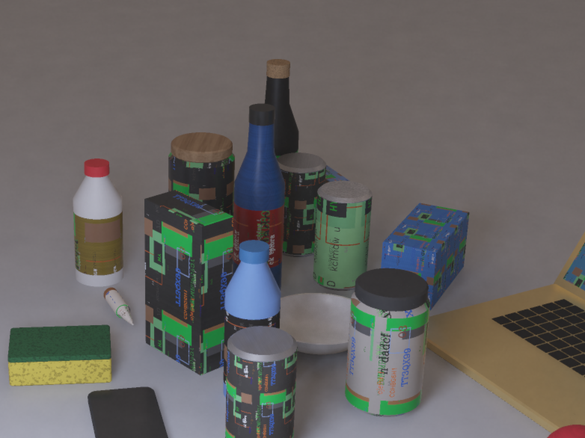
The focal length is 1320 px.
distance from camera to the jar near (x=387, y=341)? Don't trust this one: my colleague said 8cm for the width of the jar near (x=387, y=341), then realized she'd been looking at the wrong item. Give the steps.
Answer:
Actual size ≈ 7.7 cm
Endpoints: (348, 339), (425, 345)
Size in the image = √((425 − 348)² + (345 − 339)²) = 77 px
Depth = focal length × actual size / size in the image = 1320 × 7.7 / 77 = 132.0 cm
